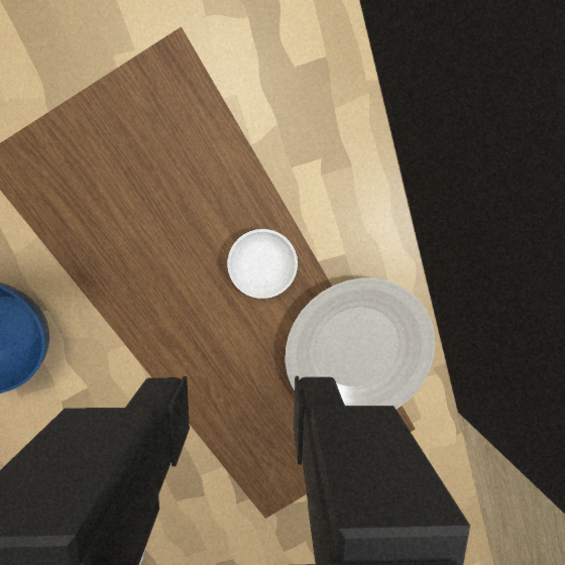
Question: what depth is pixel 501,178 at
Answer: approx. 25.7 in

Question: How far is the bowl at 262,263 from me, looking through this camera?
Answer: approx. 15 in

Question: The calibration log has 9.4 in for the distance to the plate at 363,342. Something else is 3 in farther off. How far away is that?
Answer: 12.4 in

